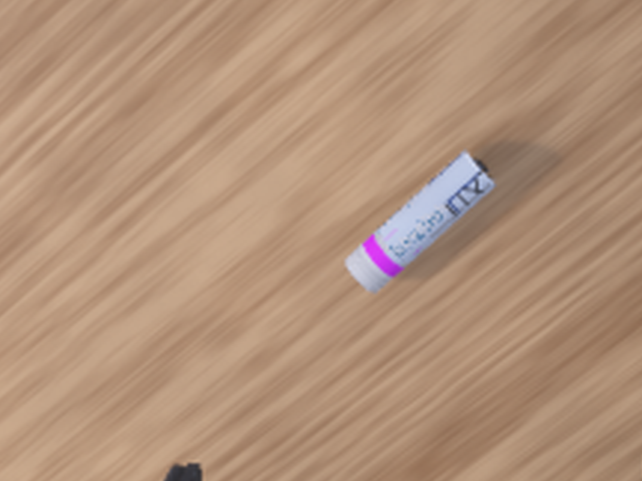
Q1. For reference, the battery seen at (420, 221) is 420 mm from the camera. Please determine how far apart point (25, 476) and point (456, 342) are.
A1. I get 249 mm.

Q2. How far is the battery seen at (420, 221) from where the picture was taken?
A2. Depth: 420 mm.

